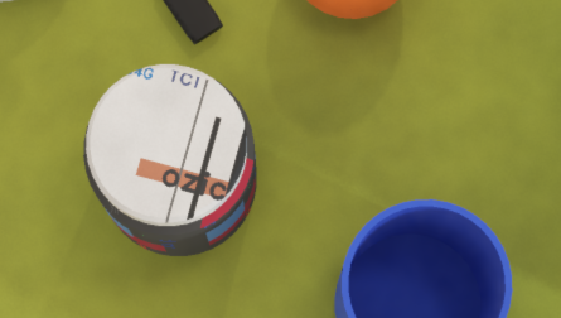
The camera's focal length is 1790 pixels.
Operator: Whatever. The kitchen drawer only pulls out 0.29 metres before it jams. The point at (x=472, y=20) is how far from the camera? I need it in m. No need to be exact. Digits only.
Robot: 0.9
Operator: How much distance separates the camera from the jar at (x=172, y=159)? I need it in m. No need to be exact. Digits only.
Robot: 0.78
